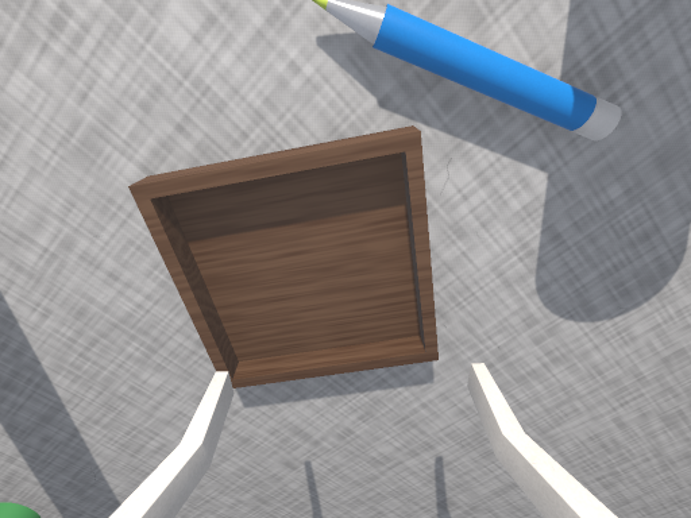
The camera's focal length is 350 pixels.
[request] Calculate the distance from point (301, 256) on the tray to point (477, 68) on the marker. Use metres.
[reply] 0.12
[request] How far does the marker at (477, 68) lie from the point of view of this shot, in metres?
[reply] 0.142
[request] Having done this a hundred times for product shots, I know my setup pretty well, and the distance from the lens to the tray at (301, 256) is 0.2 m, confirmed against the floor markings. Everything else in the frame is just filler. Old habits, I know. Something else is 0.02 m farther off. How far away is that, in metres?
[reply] 0.22
